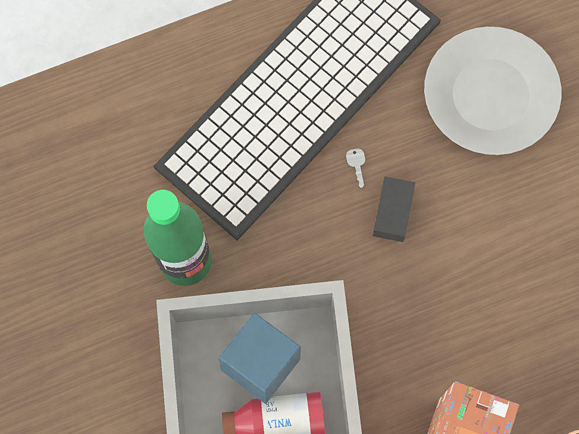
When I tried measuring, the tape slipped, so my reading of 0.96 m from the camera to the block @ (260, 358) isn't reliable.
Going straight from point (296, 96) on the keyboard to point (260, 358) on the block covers 0.33 m.
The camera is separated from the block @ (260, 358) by 1.26 m.
